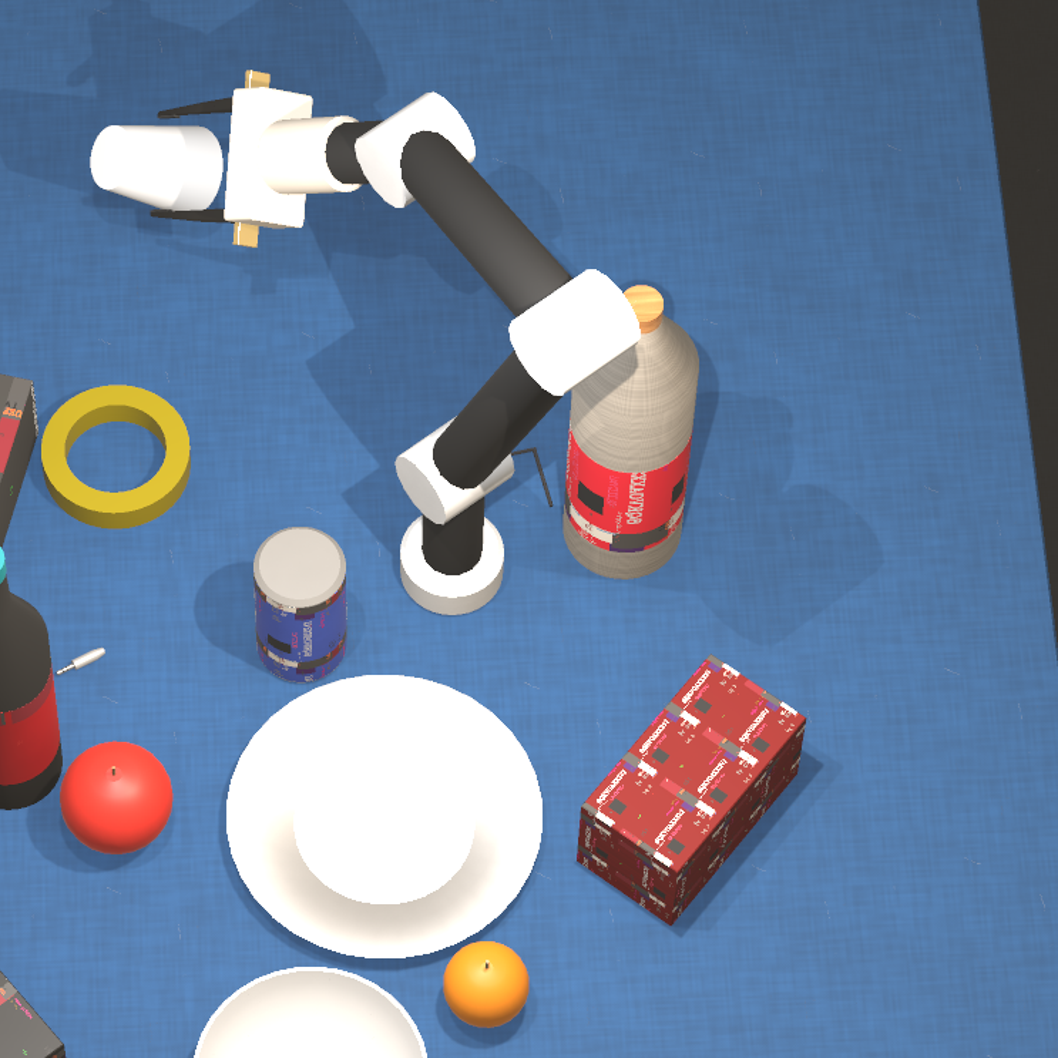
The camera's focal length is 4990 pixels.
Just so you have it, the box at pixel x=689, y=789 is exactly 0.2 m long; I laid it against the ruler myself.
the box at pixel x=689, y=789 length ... 0.2 m
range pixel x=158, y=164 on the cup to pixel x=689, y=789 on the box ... 0.71 m
